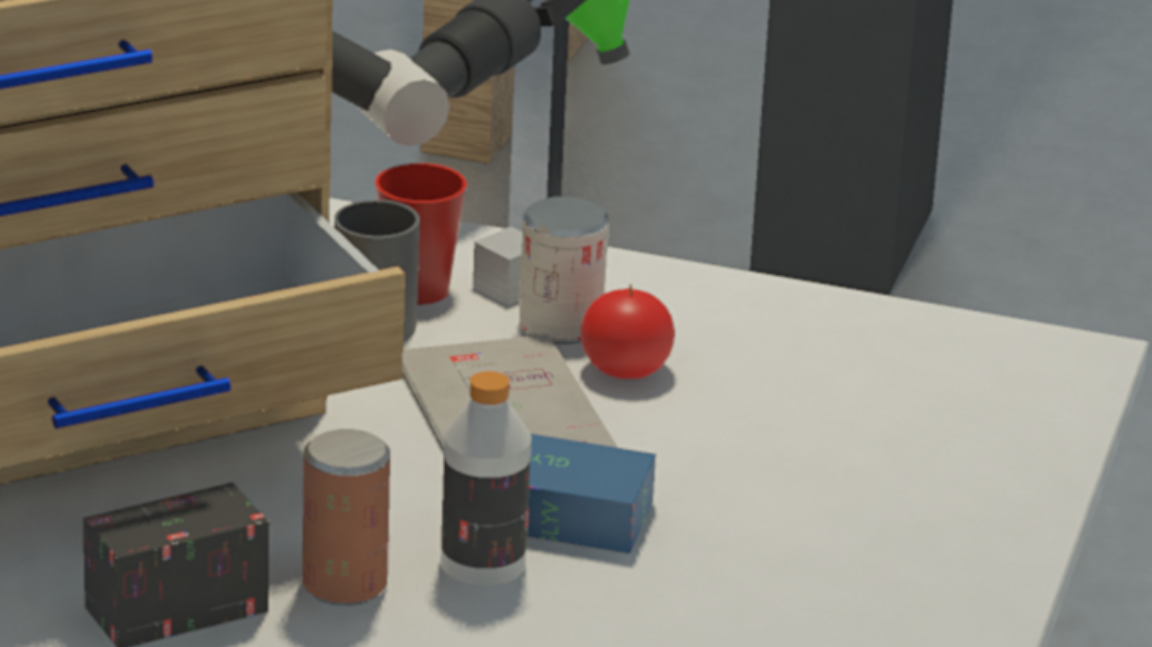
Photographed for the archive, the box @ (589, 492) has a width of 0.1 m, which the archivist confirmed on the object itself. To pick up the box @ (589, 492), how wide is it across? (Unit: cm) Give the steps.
Actual size = 10.0 cm (from the question)
Answer: 10.0 cm
